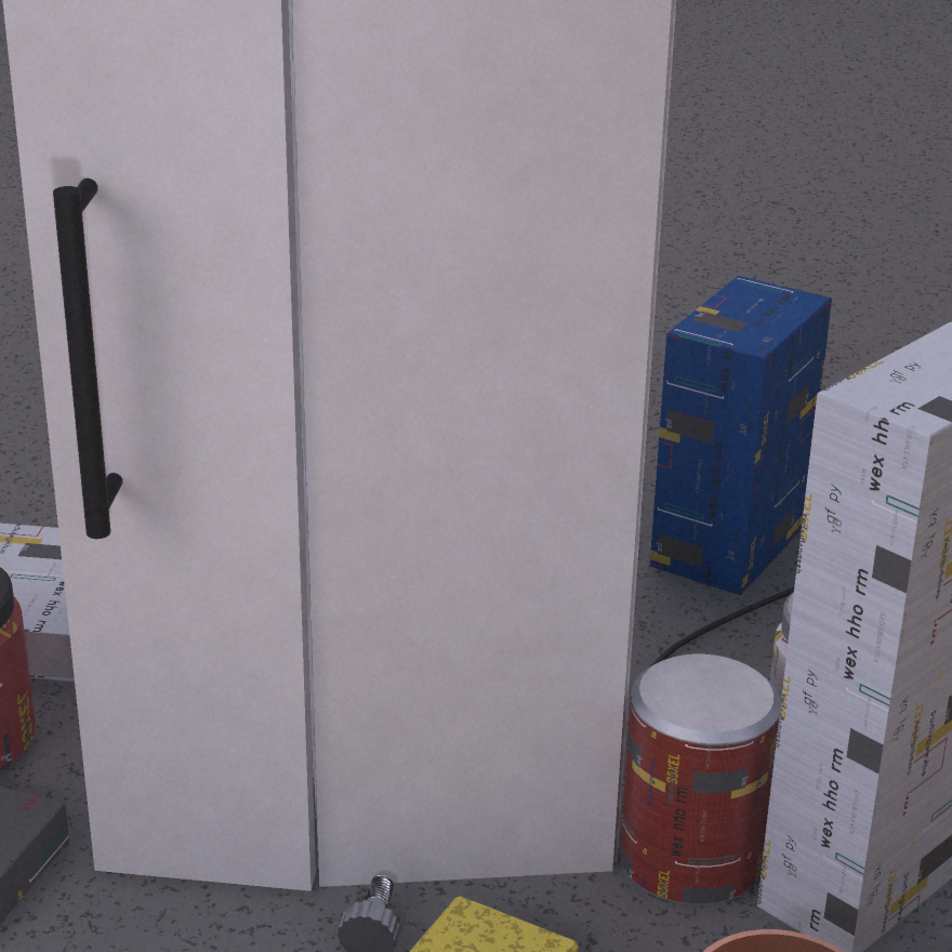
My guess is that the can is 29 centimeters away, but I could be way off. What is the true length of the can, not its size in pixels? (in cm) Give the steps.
Depth ≈ 102.2 cm
Opposite edges: (681, 903), (710, 655)
Apparent size = √((710 - 681)² + (903 - 655)²) = 250 px
Focal length ≈ 2020 px
Actual size = depth · apparent size / focal length = 102.2 · 250 / 2020 = 12.6 cm
